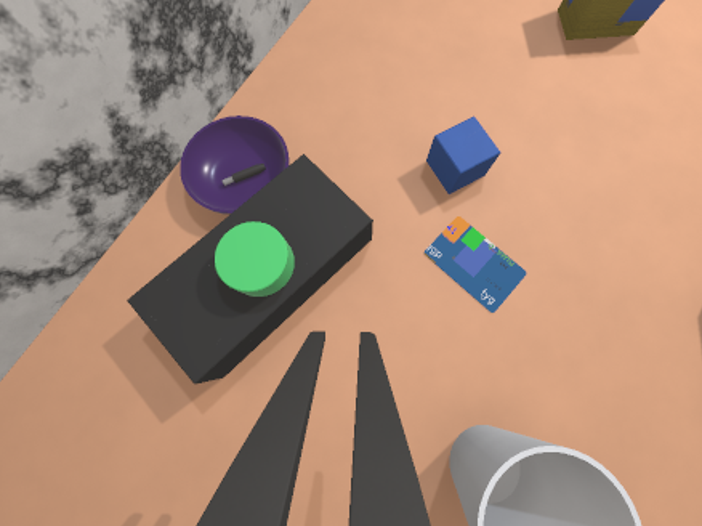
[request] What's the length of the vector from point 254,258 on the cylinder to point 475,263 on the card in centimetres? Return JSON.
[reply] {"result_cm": 20.1}
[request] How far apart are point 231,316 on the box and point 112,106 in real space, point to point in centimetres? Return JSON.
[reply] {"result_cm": 48.3}
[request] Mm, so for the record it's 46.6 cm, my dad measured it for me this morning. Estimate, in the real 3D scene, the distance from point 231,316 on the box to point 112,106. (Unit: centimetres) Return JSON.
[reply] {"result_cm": 46.6}
